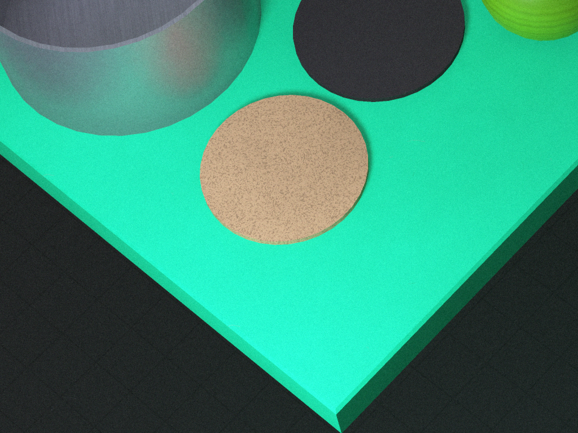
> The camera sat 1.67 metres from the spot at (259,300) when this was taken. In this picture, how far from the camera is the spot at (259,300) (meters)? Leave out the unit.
1.67
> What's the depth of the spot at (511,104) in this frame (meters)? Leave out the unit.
1.73
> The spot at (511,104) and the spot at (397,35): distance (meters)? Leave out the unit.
0.11
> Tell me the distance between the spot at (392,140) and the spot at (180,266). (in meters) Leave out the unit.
0.2
